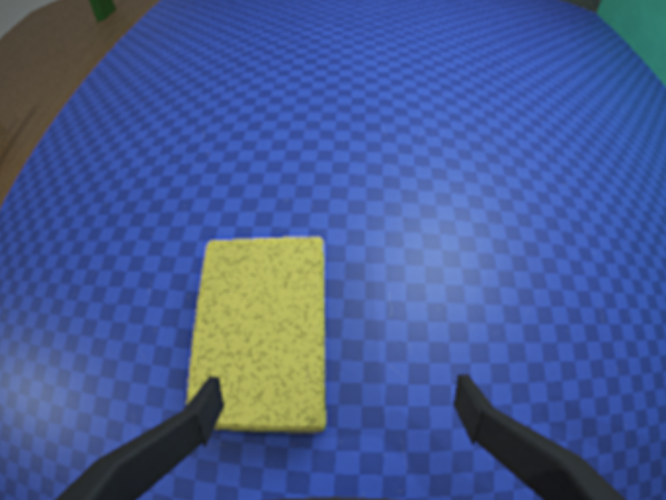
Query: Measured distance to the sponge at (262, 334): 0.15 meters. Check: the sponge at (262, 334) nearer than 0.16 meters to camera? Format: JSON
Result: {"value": true}
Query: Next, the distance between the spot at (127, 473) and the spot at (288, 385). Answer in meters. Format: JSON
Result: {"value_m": 0.08}
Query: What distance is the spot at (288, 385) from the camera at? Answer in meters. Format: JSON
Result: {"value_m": 0.14}
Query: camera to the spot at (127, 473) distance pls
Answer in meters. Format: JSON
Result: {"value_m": 0.07}
